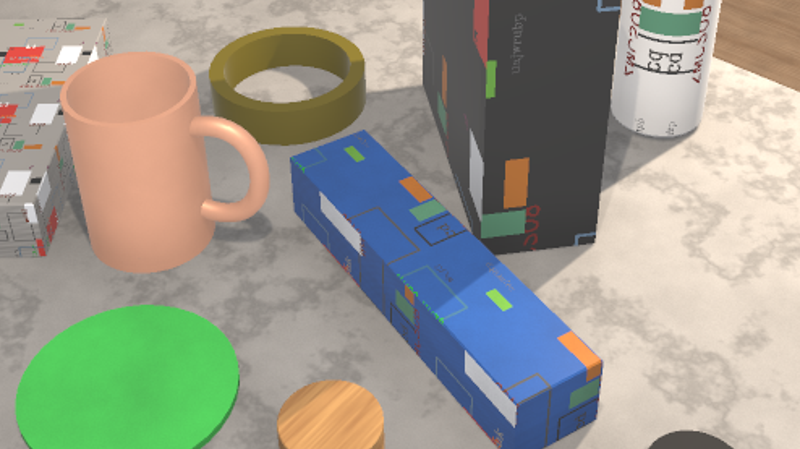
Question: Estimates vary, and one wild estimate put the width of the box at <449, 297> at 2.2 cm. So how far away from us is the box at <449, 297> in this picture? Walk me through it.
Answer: True size: about 5.6 cm
Endpoints: (396, 328), (487, 250)
Size in the image = sqrt((487 - 396)^2 + (328 - 250)^2) = 120 px
Focal length: about 1170 px
Distance from the camera = focal length * true size / size in the image = 1170 * 5.6 / 120 = 54.6 cm
